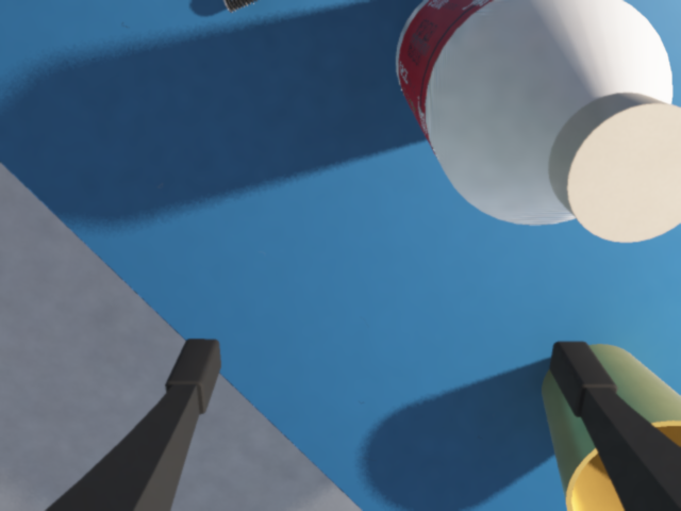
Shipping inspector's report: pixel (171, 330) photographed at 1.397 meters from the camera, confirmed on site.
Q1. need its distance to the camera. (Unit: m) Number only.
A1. 1.397

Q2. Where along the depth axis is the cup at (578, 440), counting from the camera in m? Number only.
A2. 0.31

